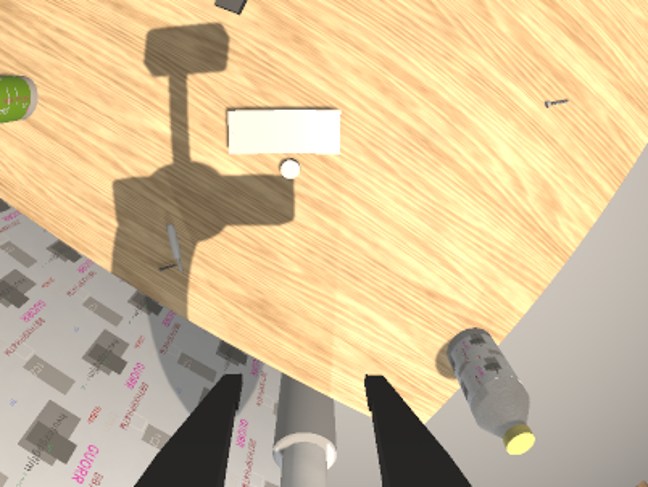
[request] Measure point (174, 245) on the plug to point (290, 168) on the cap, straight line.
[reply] roughly 157 mm
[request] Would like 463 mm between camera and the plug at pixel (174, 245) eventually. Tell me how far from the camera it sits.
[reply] roughly 469 mm
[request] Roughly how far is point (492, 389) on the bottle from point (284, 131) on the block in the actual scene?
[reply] roughly 328 mm
